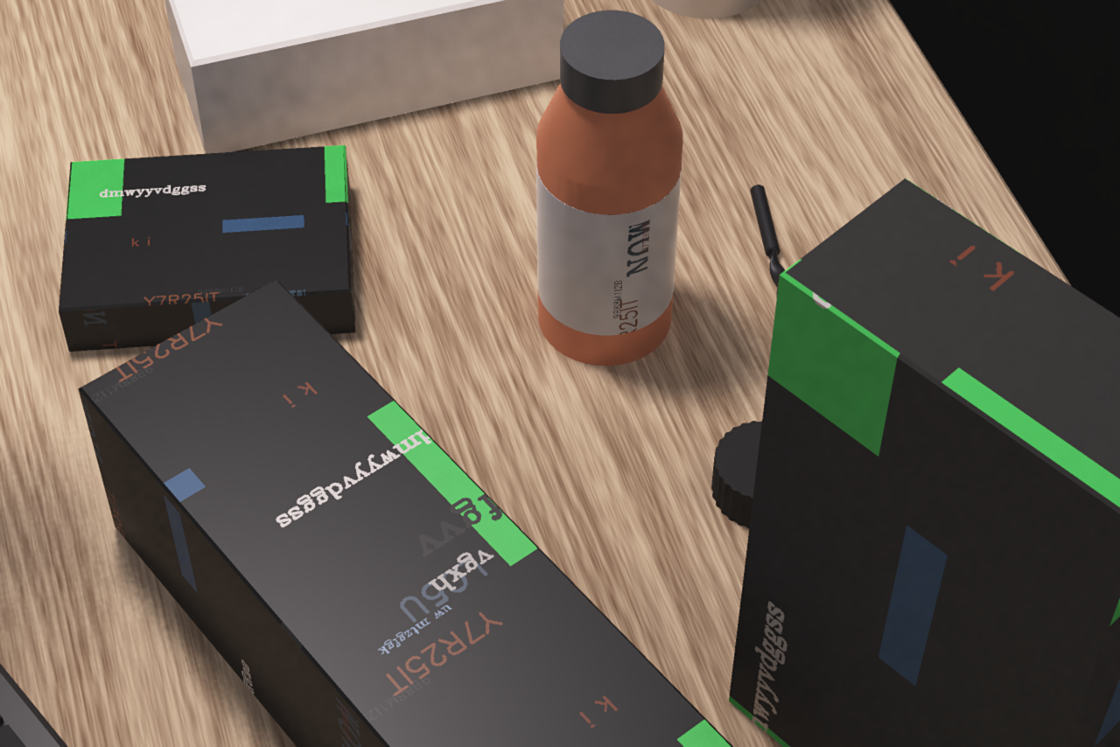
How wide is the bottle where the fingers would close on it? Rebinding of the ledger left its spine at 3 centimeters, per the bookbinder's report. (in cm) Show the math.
Distance from the camera ≈ 64.1 cm
Edge pixels: (536, 188), (680, 188)
Size in pixels = 680 - 536 = 144 px
Focal length ≈ 2140 px
True size = distance from the camera × size in pixels / focal length = 64.1 × 144 / 2140 = 4.3 cm
